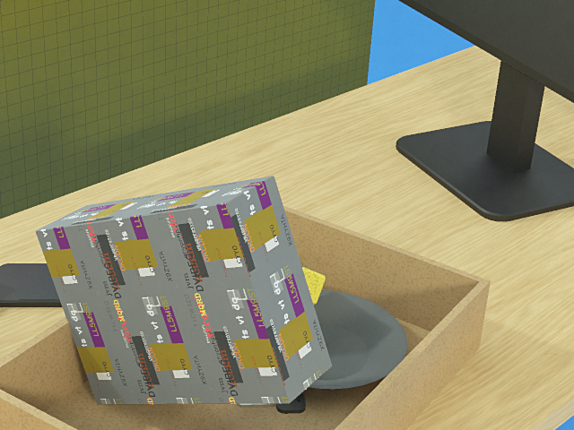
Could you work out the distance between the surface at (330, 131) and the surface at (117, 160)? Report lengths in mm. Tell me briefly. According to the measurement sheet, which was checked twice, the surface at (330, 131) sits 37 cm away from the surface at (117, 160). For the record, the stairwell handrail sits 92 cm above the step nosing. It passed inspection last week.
It's 370 mm, as stated.
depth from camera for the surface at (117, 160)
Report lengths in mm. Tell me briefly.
It's 1637 mm away.
